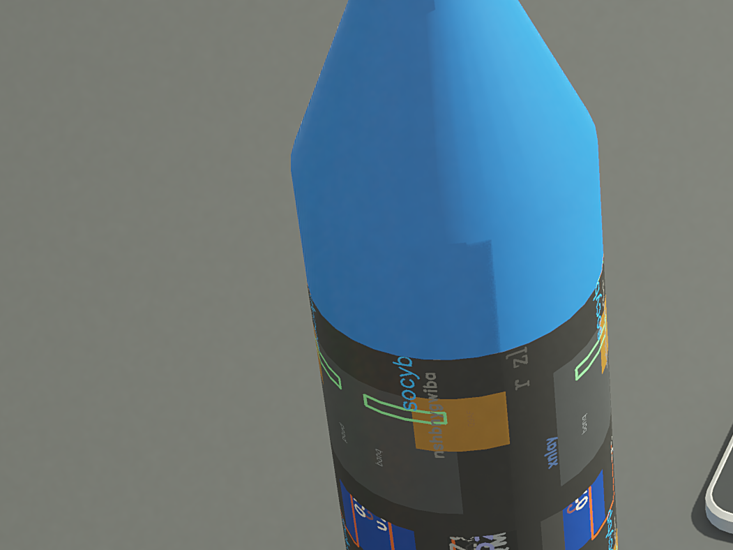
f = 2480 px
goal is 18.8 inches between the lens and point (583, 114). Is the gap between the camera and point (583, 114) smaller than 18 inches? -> Nope
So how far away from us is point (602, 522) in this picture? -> About 26.3 inches
